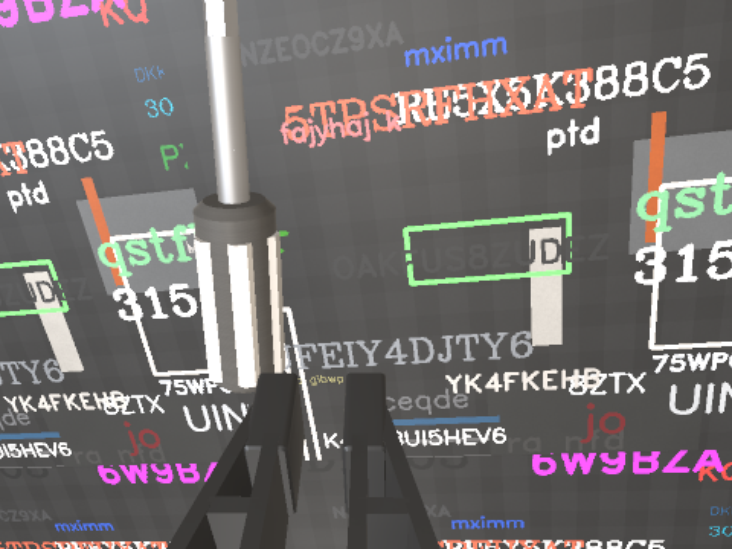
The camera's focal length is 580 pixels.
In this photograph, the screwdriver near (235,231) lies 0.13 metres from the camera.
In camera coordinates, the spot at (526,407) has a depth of 0.163 metres.
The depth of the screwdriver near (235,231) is 0.13 metres.
